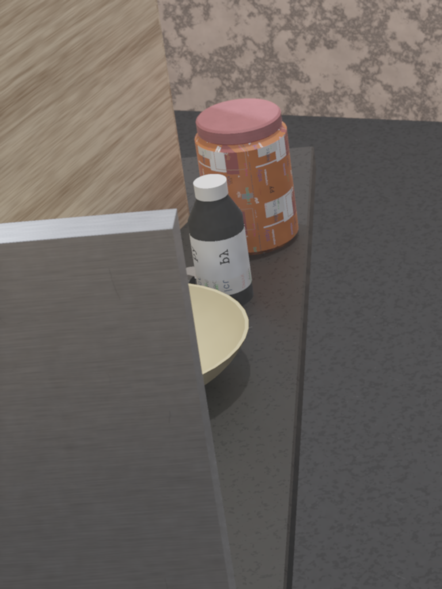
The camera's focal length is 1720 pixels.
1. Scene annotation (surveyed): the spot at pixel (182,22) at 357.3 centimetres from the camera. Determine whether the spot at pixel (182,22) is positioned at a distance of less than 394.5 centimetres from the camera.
yes
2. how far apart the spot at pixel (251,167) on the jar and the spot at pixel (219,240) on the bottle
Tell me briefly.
9.3 centimetres
